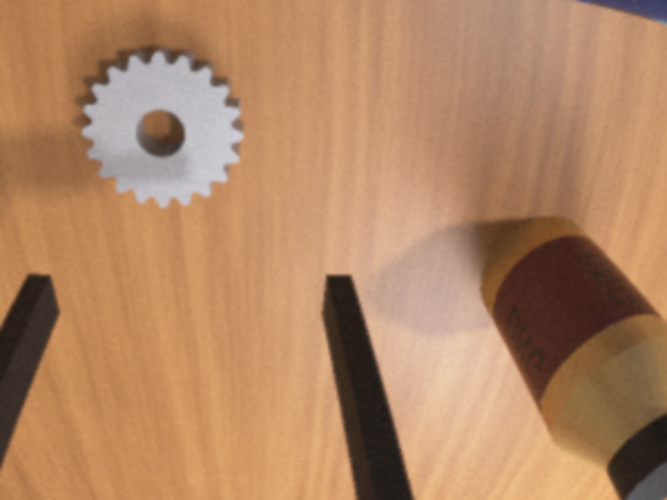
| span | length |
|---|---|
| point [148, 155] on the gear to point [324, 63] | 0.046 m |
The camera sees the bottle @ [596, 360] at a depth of 0.102 m.
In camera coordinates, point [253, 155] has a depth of 0.124 m.
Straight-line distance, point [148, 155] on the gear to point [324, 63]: 0.046 m.
